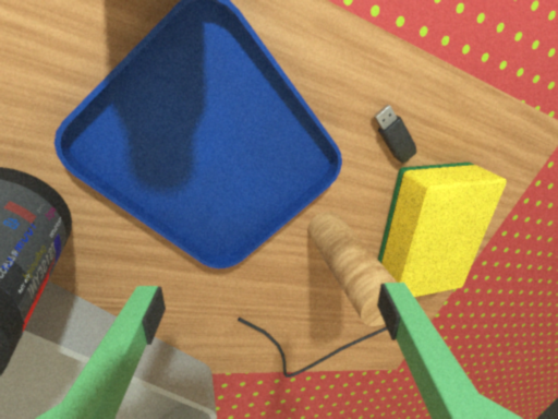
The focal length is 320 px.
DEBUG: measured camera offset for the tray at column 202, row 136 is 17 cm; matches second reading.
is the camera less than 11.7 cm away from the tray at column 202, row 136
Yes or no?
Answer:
no
